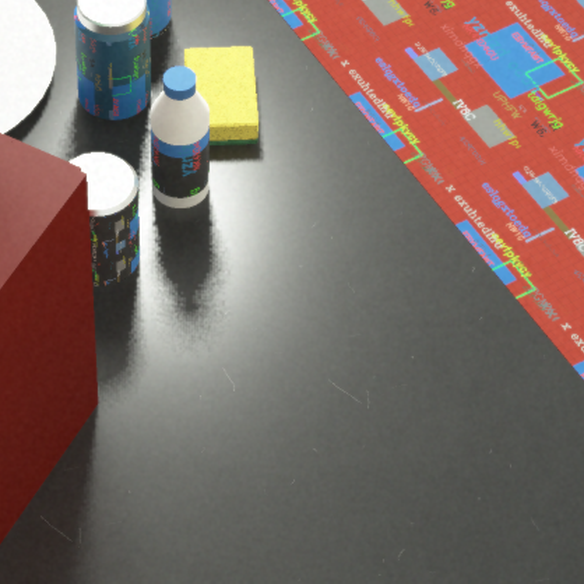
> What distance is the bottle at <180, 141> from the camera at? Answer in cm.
About 227 cm.
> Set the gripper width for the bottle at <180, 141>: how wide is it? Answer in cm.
About 5 cm across.
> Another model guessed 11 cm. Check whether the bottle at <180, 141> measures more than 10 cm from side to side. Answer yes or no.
no
